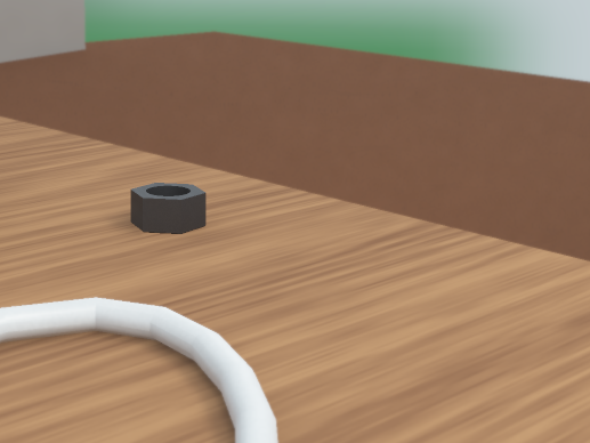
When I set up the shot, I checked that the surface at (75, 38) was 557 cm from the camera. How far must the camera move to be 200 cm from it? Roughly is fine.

That would be 357 cm.

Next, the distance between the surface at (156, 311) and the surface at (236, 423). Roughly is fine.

5 cm

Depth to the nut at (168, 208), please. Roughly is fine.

Depth: 29 cm.

